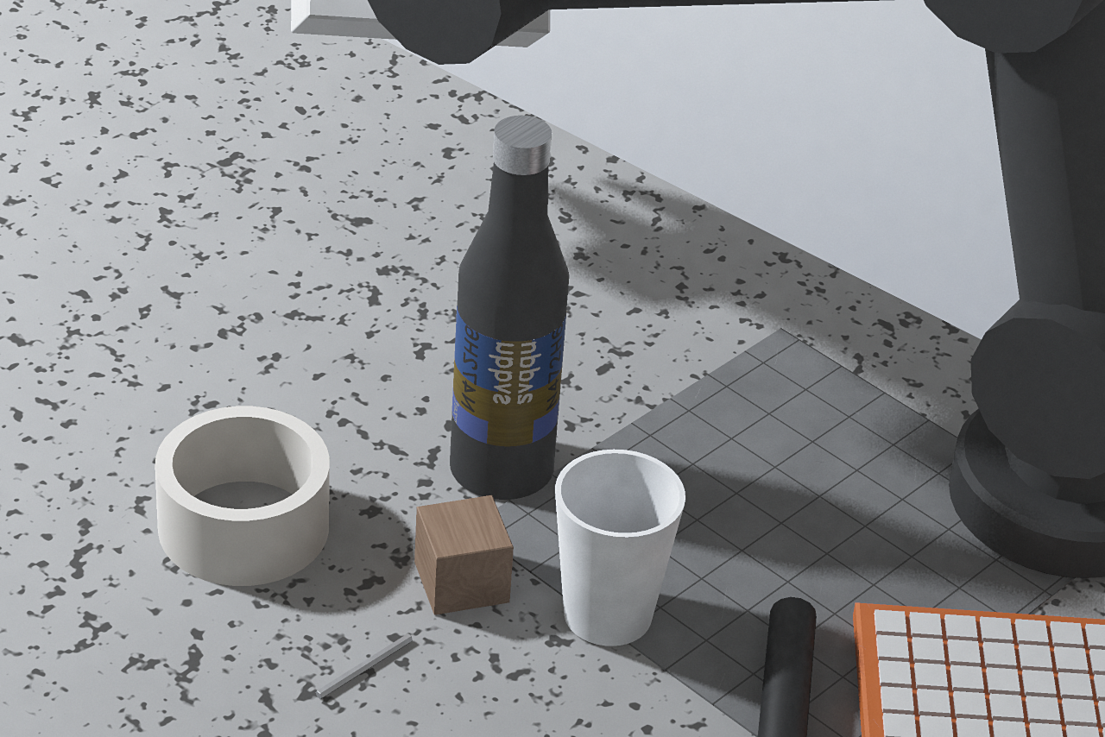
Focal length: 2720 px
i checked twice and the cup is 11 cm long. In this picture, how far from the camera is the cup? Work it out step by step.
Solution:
Physical size ≈ 11.0 cm (your figure)
Edges: (579, 636), (632, 451)
Size in the image = √((632 − 579)² + (636 − 451)²) = 192 px
Distance from the camera = focal length × physical size / size in the image = 2720 × 11.0 / 192 = 155.8 cm
